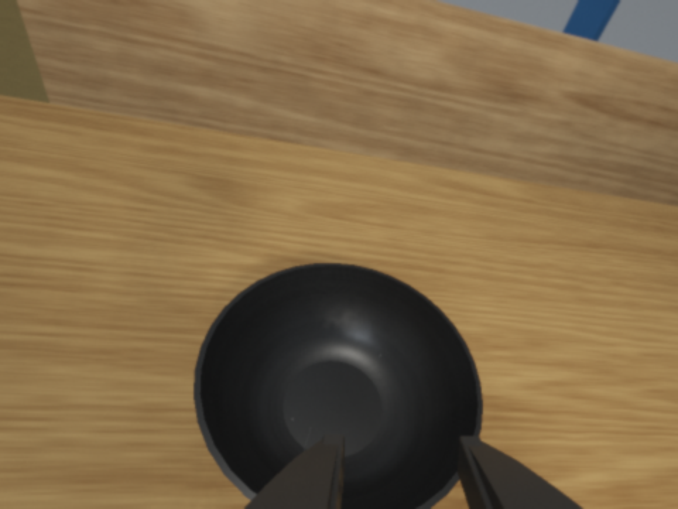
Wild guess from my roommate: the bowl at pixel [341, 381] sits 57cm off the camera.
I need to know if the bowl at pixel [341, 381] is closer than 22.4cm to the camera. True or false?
False.
